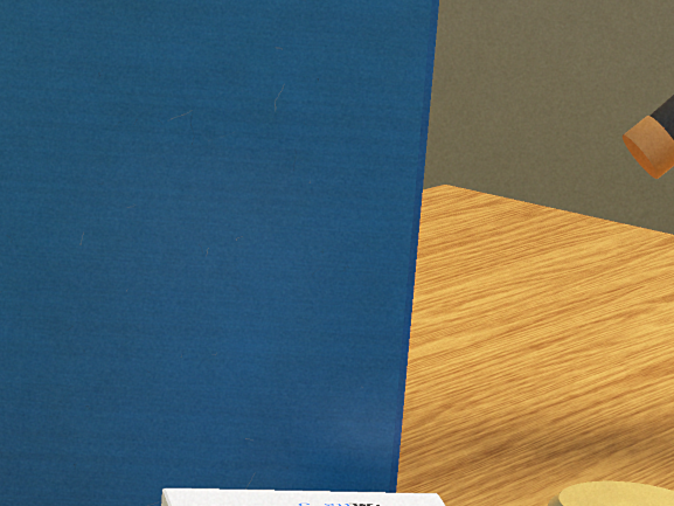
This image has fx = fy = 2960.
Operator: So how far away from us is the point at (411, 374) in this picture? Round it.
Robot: 70 inches
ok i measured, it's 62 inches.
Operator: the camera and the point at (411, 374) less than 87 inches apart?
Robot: yes
